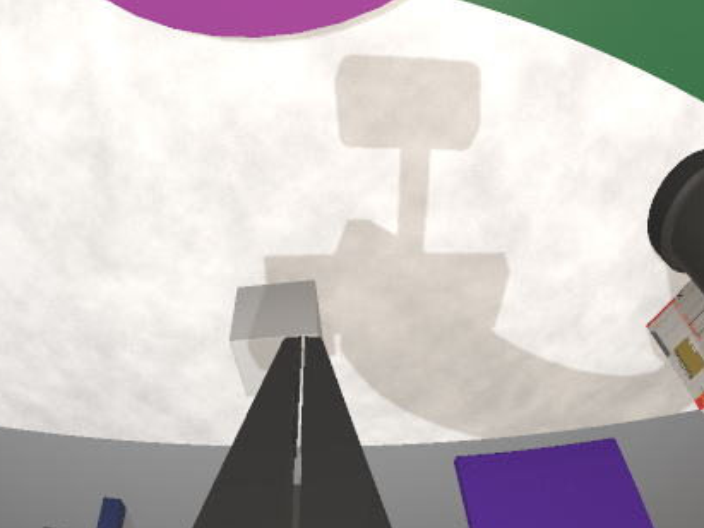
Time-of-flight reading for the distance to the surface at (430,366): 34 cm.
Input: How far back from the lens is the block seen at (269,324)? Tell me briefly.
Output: The depth is 26 cm.
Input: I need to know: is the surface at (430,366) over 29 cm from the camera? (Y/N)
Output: Y
